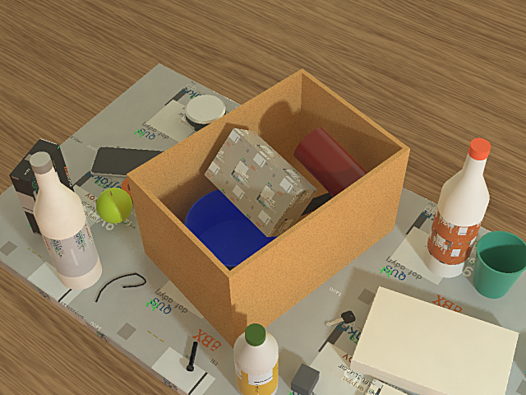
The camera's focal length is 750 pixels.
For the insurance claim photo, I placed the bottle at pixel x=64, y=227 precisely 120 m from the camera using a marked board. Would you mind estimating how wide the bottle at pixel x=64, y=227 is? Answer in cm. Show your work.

120 m can't be right, so I'll go by the picture.
Distance: about 119.7 cm
Opposite edges: (39, 229), (83, 211)
Apparent span = sqrt((83 - 39)^2 + (229 - 211)^2) = 48 px
Actual span = distance * apparent span / focal length = 119.7 * 48 / 750 = 7.7 cm
